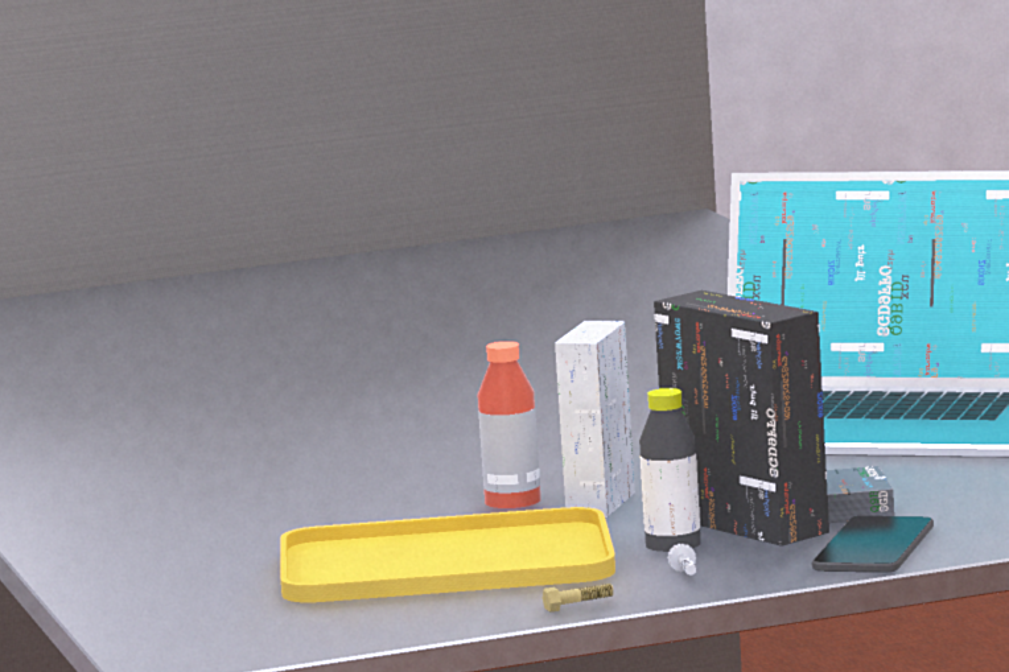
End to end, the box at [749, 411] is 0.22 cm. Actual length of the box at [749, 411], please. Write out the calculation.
0.22 cm can't be right, so I'll go by the picture.
Distance ≈ 412.5 cm
Edges: (735, 295), (747, 537)
Apparent size = √((747 − 735)² + (537 − 295)²) = 242 px
Focal length ≈ 4560 px
Physical size = distance × apparent size ÷ focal length = 412.5 × 242 ÷ 4560 = 21.9 cm
